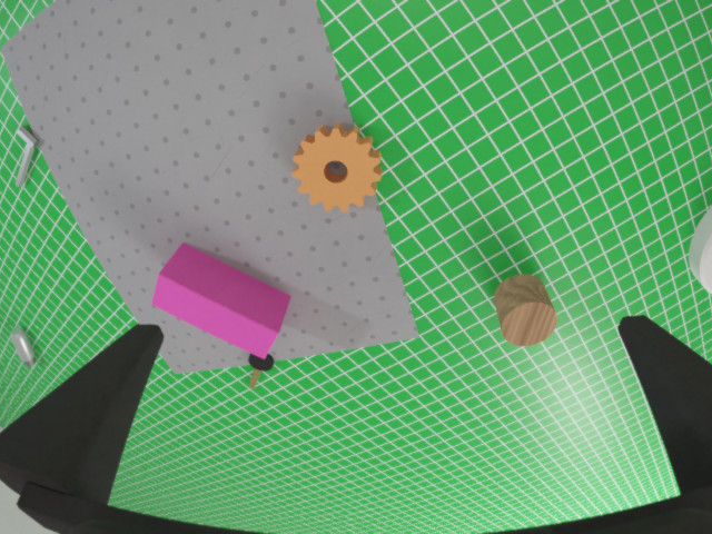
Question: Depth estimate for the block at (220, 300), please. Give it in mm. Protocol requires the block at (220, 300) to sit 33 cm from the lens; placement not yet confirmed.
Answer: 283

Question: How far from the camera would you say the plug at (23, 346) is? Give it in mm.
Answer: 387

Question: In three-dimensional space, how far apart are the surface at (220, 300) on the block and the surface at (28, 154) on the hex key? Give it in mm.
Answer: 203

